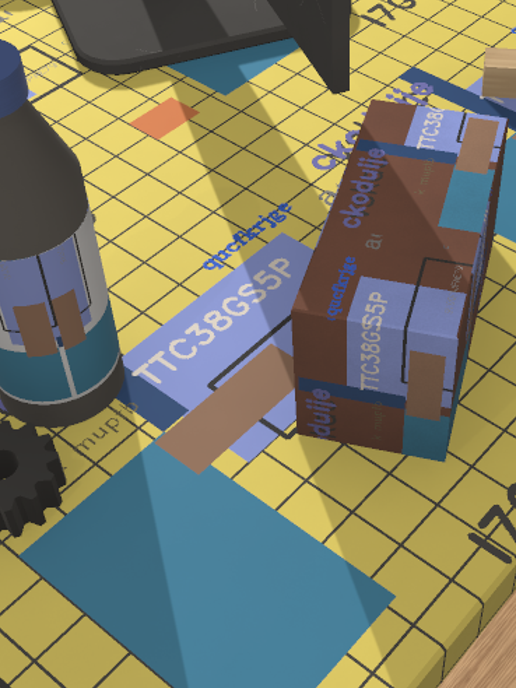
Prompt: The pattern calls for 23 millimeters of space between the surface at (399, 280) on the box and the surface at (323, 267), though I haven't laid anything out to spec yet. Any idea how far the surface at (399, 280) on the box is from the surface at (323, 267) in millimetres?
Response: 29 millimeters

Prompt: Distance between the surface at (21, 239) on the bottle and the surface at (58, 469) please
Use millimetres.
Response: 97 millimeters

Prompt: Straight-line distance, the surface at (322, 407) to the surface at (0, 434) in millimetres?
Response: 126 millimeters

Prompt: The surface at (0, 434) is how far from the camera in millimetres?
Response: 444 millimeters

